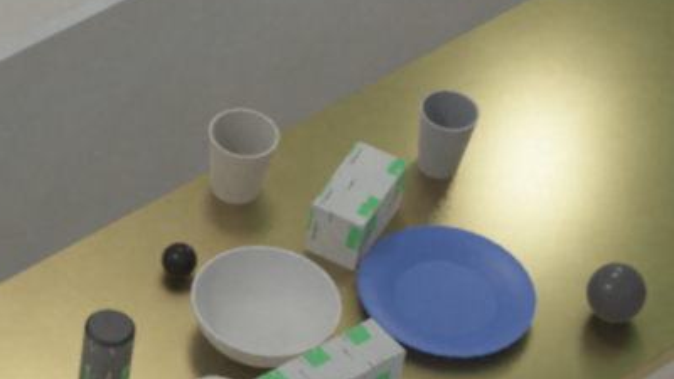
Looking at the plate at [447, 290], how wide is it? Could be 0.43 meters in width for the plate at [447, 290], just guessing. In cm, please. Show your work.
Distance ≈ 362.7 cm
Opposite edges: (359, 291), (534, 291)
Size in pixels = 534 − 359 = 175 px
Focal length ≈ 3290 px
True size = distance × size in pixels / focal length = 362.7 × 175 / 3290 = 19.3 cm
